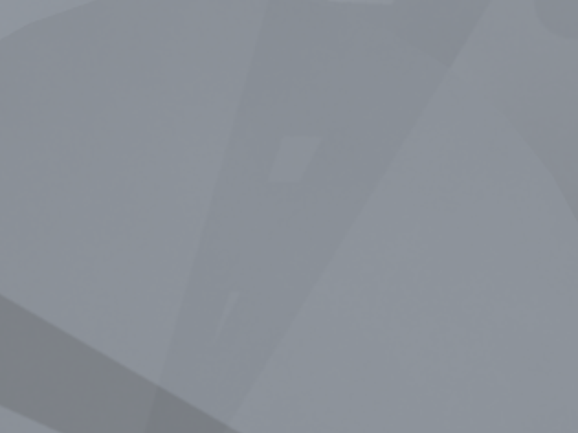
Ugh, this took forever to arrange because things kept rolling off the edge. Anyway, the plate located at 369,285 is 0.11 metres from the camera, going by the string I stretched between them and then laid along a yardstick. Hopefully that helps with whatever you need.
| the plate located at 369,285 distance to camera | 0.11 metres. |
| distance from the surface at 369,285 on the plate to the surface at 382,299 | 0.002 metres. |
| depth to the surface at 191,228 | 0.112 metres. |
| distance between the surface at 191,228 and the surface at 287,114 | 0.016 metres. |
